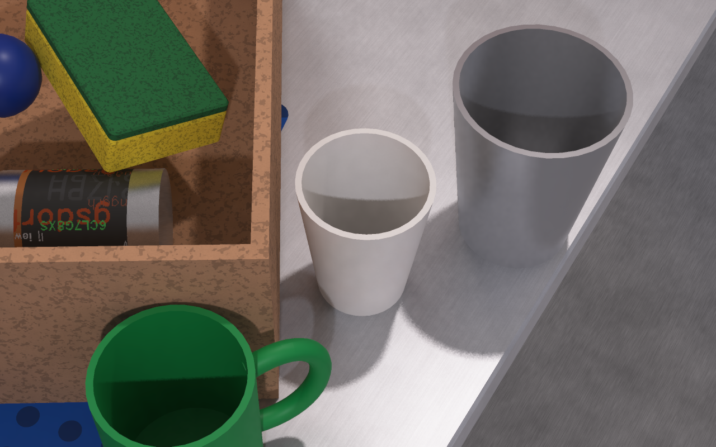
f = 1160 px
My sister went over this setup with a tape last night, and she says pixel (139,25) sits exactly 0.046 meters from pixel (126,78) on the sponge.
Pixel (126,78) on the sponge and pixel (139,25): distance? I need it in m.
0.046 meters
